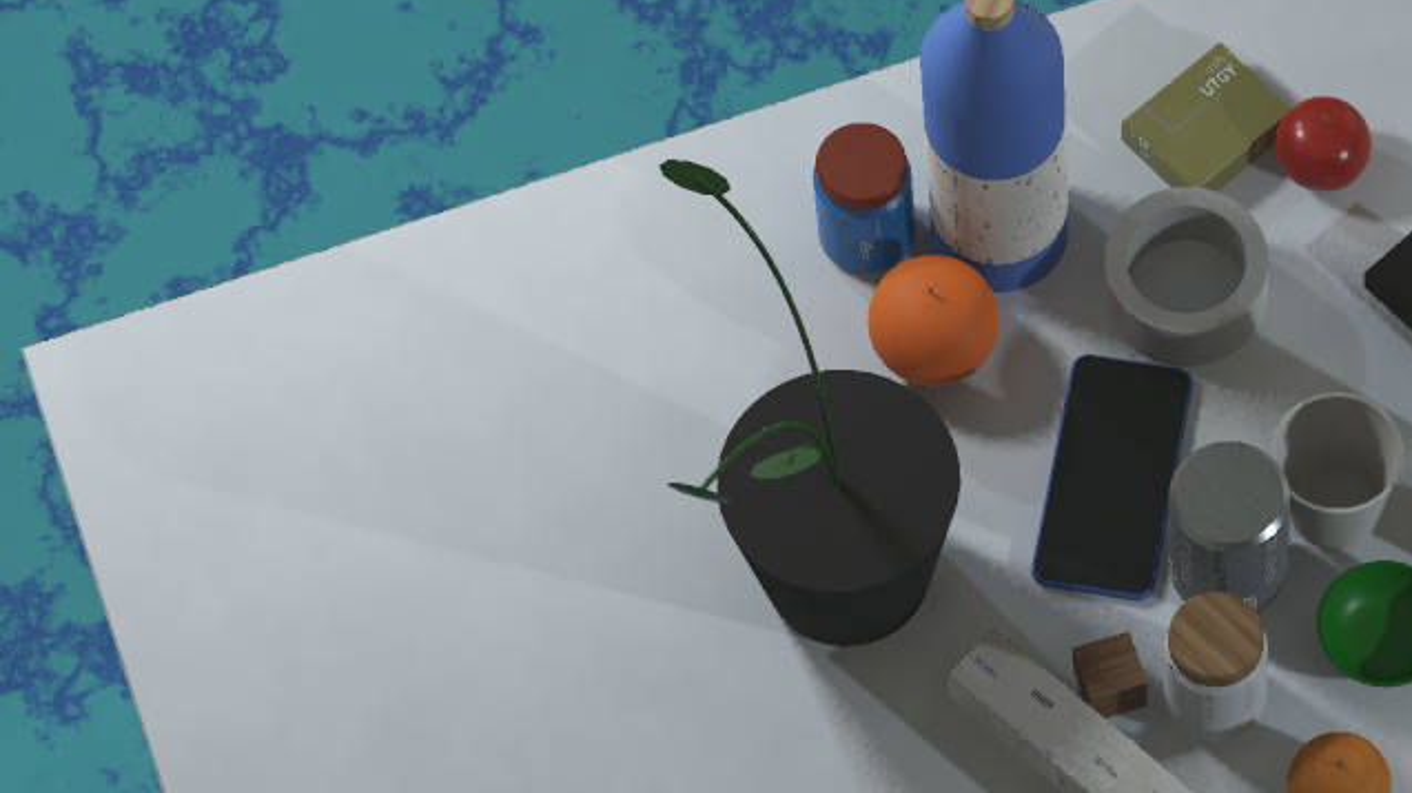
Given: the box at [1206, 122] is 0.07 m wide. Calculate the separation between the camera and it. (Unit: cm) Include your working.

Actual span ≈ 7.0 cm (your figure)
Opposite edges: (1153, 170), (1260, 81)
Span in the image = √((1260 − 1153)² + (170 − 81)²) = 139 px
Focal length ≈ 6720 px
Distance from the camera = focal length × actual span ÷ span in the image = 6720 × 7.0 ÷ 139 = 338.4 cm
